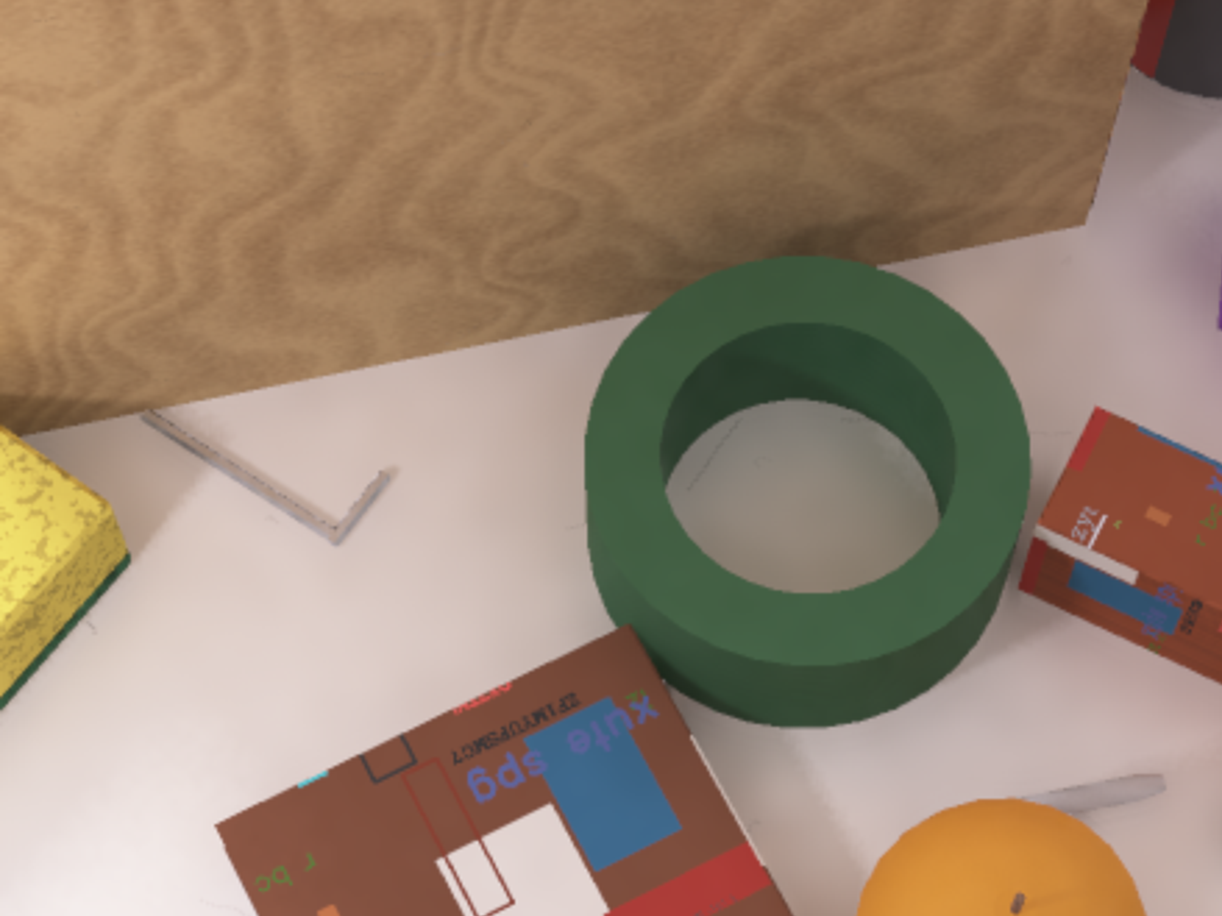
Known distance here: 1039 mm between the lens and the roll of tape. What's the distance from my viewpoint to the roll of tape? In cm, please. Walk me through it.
Depth ≈ 103.9 cm (from the question)
So the depth is 103.9 cm.
